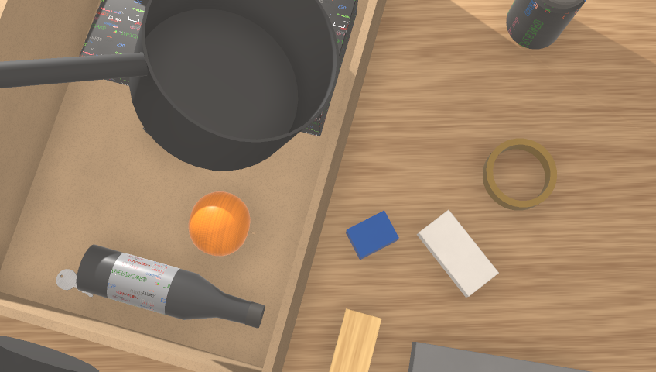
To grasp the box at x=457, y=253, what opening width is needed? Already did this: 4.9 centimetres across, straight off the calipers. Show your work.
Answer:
Actual span = 4.9 cm (as stated)
There's nothing to calculate: the width is 4.9 cm.
